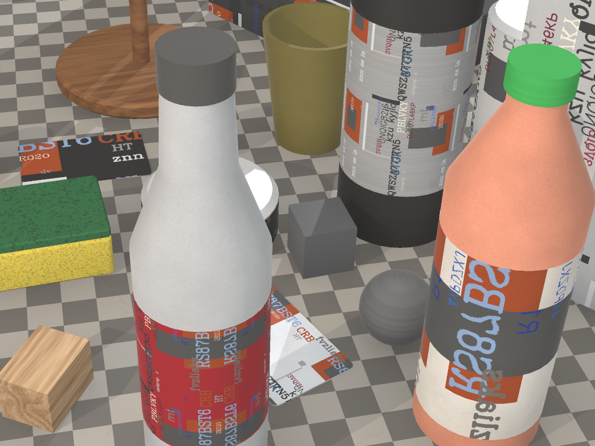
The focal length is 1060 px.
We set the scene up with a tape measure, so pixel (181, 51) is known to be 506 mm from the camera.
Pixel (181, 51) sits 506 mm from the camera.
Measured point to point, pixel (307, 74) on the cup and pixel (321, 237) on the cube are 171 mm apart.
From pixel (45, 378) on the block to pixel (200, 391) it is 147 mm.
